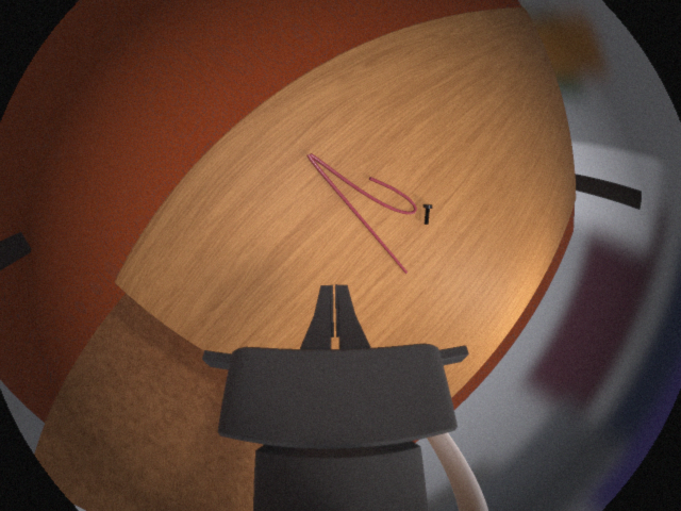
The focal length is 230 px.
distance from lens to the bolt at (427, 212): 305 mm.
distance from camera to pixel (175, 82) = 564 mm
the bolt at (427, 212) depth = 305 mm
